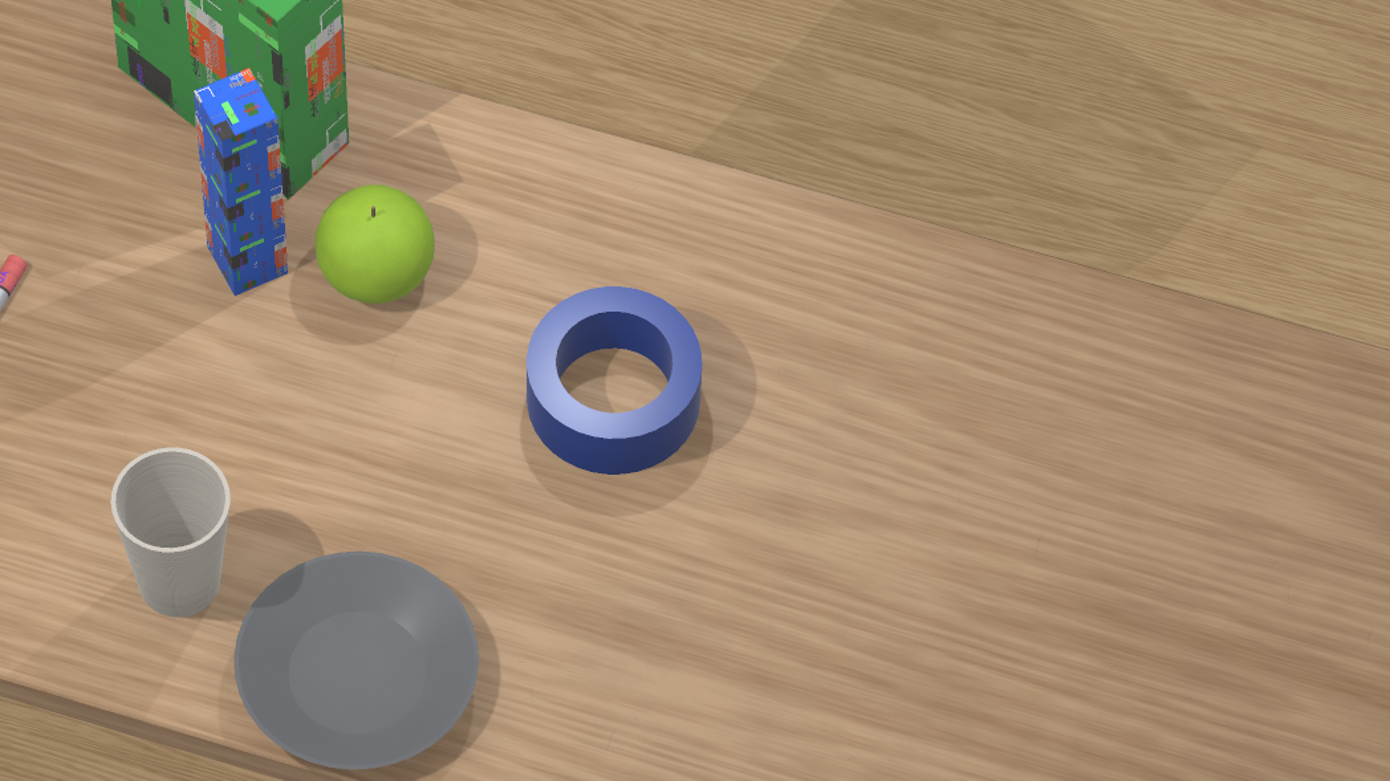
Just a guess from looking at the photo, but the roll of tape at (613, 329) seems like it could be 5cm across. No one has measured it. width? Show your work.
Distance ~ 397.7 cm
Opposite edges: (527, 380), (700, 380)
Size in pixels = 700 - 527 = 173 px
Focal length ~ 6140 px
Physical size = distance * size in pixels / focal length = 397.7 * 173 / 6140 = 11.2 cm
